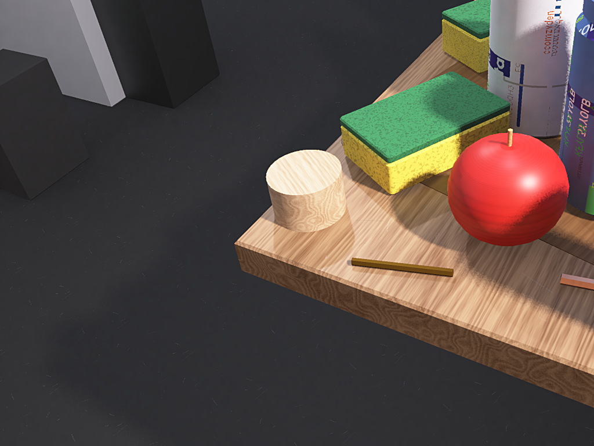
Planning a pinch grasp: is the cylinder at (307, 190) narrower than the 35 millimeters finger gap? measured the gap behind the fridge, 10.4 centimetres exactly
no
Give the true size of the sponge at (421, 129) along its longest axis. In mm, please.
The true length of the sponge at (421, 129), not its pixel size, is 113 millimeters.
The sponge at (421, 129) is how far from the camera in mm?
Seen from the camera, the sponge at (421, 129) lies at a depth of 440 millimeters.
